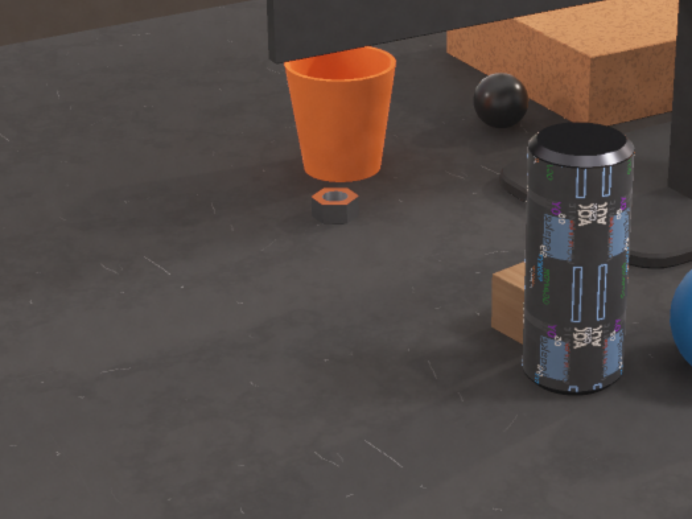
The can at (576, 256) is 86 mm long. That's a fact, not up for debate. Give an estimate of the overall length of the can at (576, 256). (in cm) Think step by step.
True size ≈ 8.6 cm, as given
No estimate is needed, so the answer is 8.6 cm.
